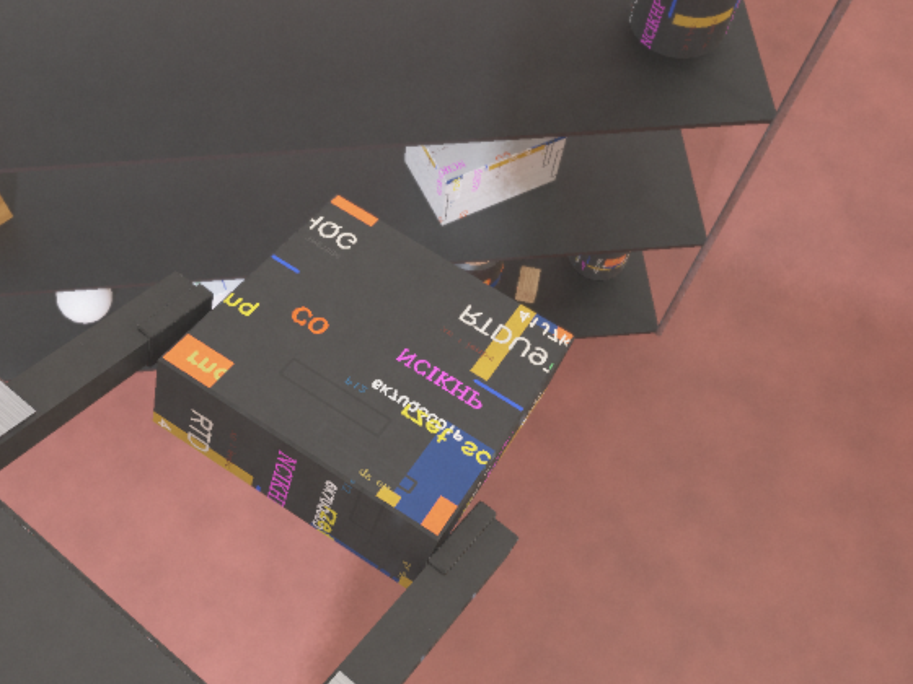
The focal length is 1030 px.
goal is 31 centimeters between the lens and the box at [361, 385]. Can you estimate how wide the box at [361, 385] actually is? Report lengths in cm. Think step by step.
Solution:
Depth ≈ 25.4 cm
Opposite edges: (232, 292), (494, 465)
Size in the image = √((494 − 232)² + (465 − 292)²) = 314 px
True size = depth × size in the image / focal length = 25.4 × 314 / 1030 = 7.7 cm
